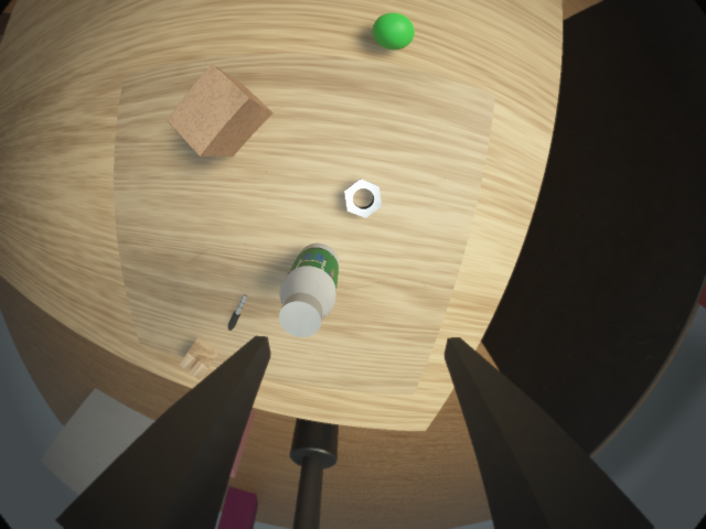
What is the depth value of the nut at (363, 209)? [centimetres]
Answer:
24.8
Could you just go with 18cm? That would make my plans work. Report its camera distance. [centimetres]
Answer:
24.8
